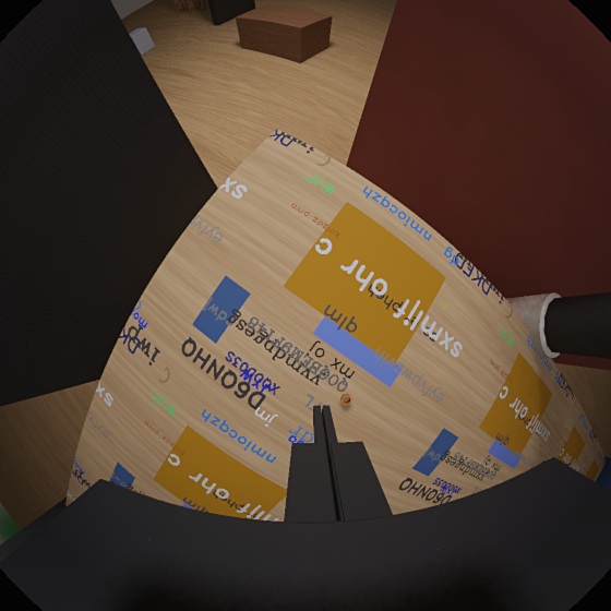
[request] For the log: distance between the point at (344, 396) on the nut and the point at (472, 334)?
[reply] approx. 159 mm
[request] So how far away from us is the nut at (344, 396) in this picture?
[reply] approx. 222 mm
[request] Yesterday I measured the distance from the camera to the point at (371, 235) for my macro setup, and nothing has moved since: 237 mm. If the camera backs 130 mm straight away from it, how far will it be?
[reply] 367 mm
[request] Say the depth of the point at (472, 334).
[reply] approx. 234 mm
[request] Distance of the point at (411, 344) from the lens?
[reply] approx. 232 mm
